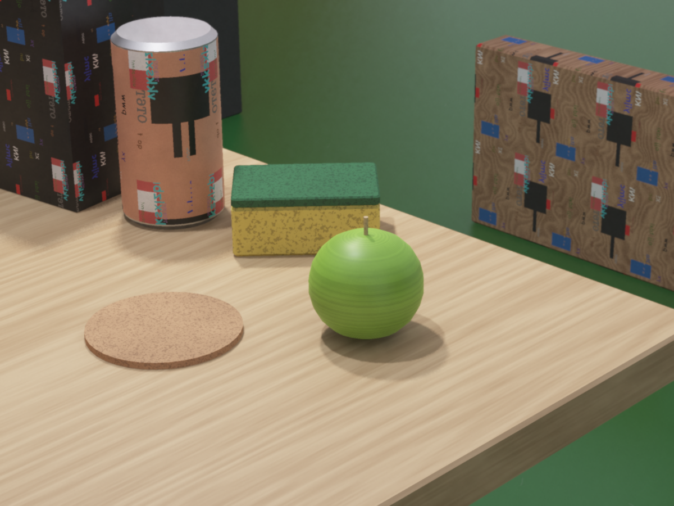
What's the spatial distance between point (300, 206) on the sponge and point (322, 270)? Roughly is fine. approximately 12 centimetres
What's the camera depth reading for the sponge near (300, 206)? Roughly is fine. approximately 96 centimetres
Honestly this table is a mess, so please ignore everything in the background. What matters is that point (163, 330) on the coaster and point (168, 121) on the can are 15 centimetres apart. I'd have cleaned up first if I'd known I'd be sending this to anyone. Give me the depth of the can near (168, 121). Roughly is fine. approximately 91 centimetres
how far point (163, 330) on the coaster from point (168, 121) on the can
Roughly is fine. 15 centimetres
